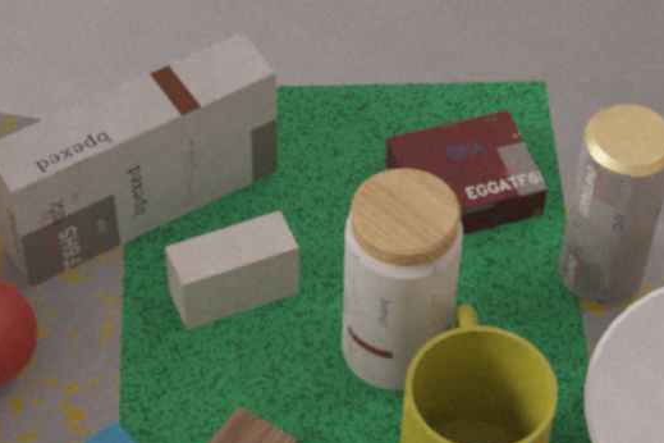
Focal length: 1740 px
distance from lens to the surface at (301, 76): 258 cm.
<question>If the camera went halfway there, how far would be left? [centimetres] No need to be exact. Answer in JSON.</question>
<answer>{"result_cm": 129}</answer>
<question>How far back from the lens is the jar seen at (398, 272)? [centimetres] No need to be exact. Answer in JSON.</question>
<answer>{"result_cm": 110}</answer>
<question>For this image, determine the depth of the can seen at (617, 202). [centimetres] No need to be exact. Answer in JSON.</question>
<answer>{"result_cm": 117}</answer>
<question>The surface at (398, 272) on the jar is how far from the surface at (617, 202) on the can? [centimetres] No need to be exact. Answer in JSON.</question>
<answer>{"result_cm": 17}</answer>
